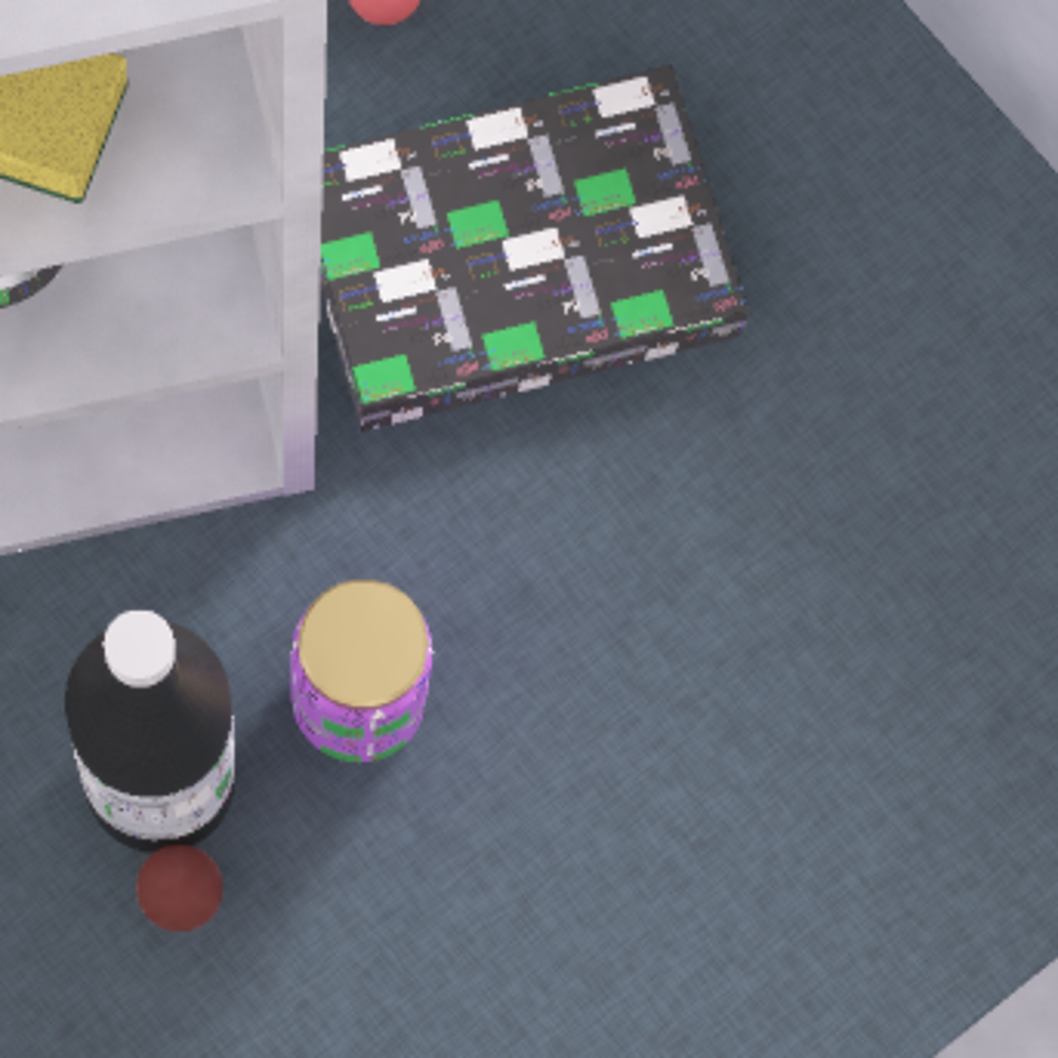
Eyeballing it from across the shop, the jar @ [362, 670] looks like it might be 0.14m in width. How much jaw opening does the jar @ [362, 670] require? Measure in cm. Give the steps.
Distance from the camera: about 186.7 cm
Endpoints: (294, 670), (430, 670)
Span in pixels = 430 - 294 = 136 px
Focal length: about 3960 px
Real span = distance from the camera * span in pixels / focal length = 186.7 * 136 / 3960 = 6.4 cm
